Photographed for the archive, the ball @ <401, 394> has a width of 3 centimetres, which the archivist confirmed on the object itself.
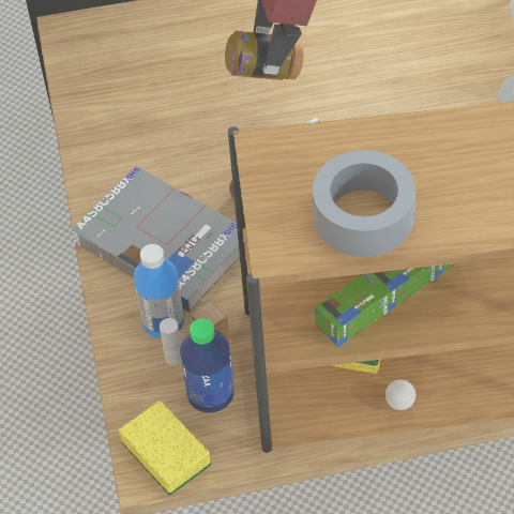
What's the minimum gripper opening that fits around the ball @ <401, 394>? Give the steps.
Real size = 3.0 cm (as stated)
No estimate is needed, so the answer is 3.0 cm.
